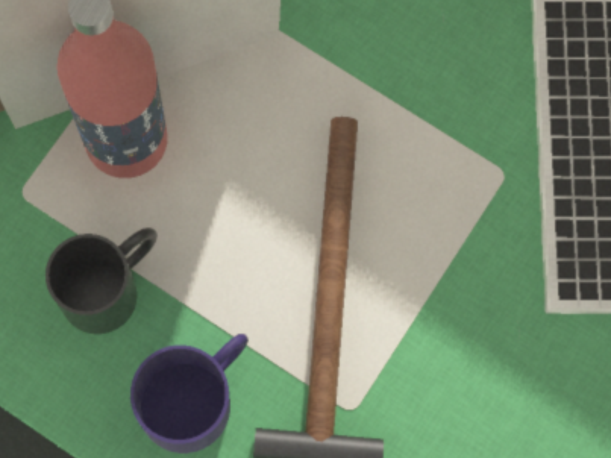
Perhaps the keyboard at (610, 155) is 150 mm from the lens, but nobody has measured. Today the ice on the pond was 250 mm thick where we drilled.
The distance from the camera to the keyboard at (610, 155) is 1274 mm.
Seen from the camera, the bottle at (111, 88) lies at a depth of 1069 mm.
